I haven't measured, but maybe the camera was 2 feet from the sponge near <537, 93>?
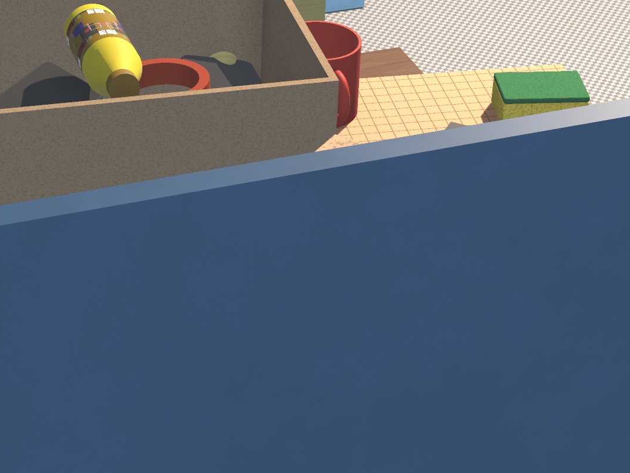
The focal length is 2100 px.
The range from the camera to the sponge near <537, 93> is 7 feet.
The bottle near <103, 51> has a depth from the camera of 7 feet.
